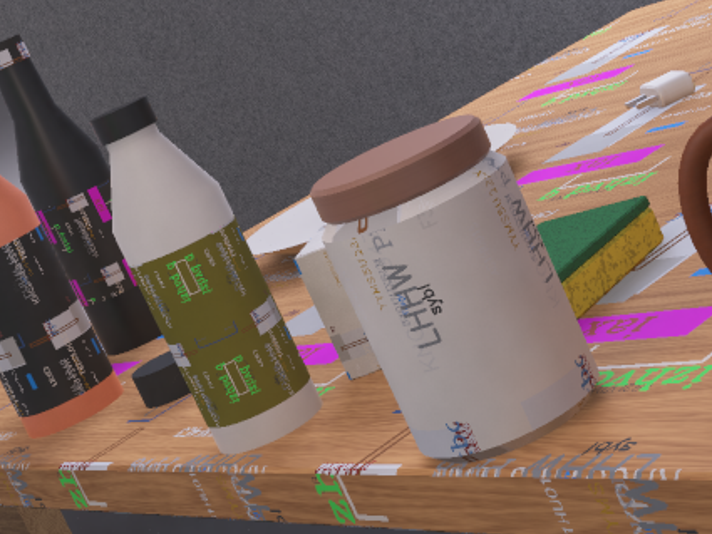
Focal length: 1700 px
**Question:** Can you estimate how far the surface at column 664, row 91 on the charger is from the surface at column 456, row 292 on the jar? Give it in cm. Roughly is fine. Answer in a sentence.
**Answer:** From the surface at column 456, row 292 on the jar to the surface at column 664, row 91 on the charger it is 59 cm.

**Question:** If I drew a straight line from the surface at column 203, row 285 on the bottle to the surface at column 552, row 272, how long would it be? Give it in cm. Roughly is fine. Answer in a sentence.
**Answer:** As the crow flies, the surface at column 203, row 285 on the bottle to the surface at column 552, row 272 is 20 cm.

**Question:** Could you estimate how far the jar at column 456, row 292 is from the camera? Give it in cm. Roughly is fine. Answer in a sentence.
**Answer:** Along the camera's viewing axis, the jar at column 456, row 292 is 64 cm out.

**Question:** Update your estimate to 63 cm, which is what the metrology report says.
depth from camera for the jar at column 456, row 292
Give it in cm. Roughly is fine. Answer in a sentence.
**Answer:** The jar at column 456, row 292 has a depth from the camera of 63 cm.

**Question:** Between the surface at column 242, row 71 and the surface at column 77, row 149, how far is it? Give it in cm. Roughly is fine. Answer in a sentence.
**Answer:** The direct distance between the surface at column 77, row 149 and the surface at column 242, row 71 works out to 364 cm.

